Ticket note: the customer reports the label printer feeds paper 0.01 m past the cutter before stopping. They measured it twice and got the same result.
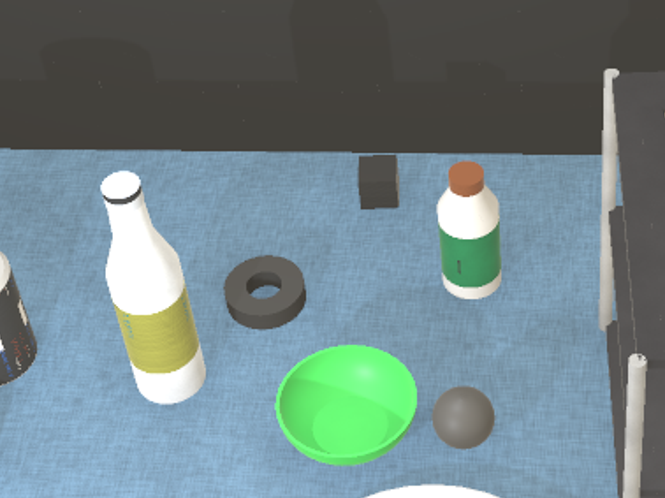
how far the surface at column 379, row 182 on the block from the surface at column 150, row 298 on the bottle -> 0.3 m.
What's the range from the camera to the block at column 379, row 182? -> 1.54 m.
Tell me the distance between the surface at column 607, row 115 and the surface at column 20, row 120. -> 0.83 m.
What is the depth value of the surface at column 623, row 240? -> 1.3 m.
